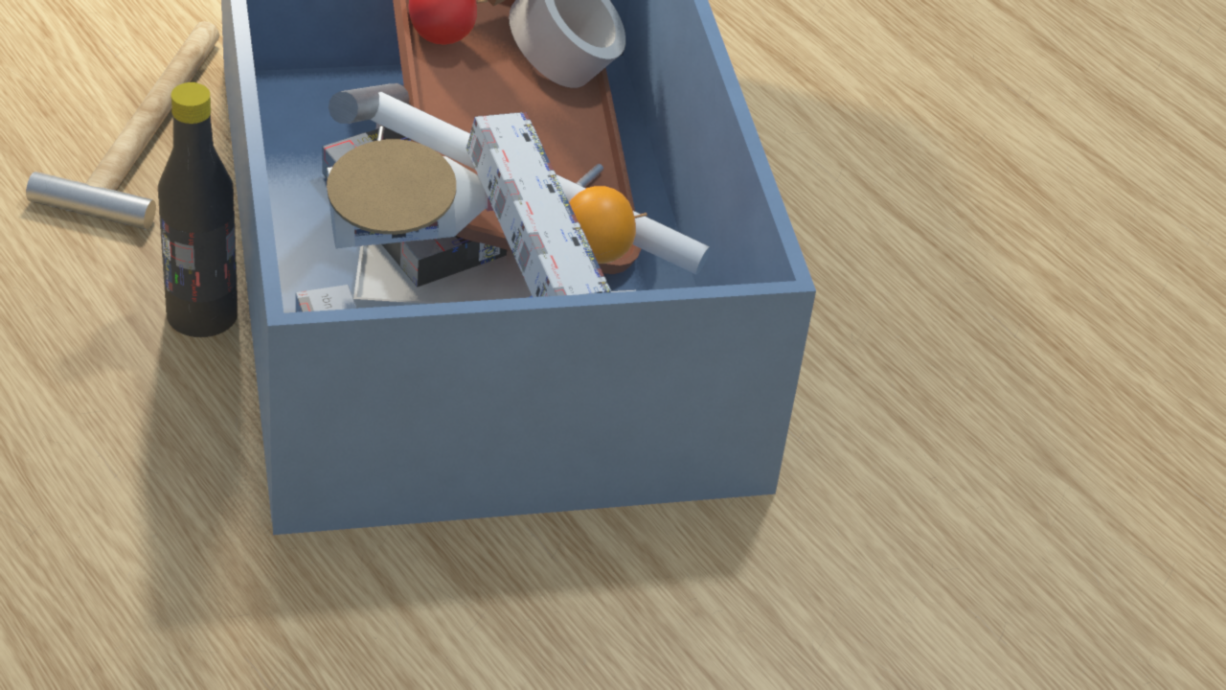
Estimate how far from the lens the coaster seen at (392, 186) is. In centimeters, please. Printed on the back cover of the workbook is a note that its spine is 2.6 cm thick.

179 cm

